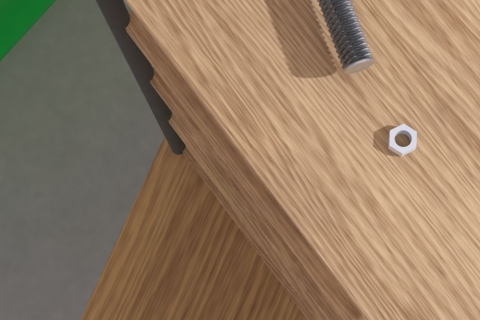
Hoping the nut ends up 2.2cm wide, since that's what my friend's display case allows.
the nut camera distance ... 64.2cm
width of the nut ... 1.8cm
